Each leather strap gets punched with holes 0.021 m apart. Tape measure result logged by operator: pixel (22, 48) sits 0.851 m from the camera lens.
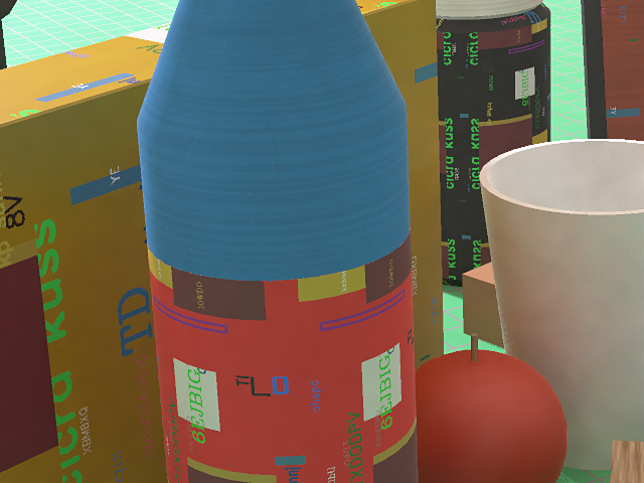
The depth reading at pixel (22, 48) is 0.851 m.
